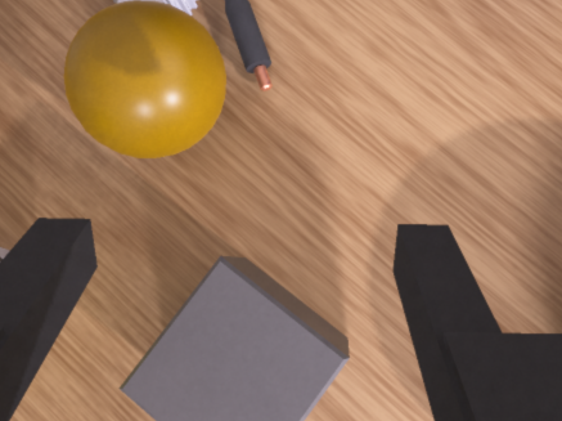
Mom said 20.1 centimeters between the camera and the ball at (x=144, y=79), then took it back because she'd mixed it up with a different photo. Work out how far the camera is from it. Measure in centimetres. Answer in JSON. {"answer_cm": 19.2}
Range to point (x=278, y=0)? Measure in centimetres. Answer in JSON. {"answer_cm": 25.1}
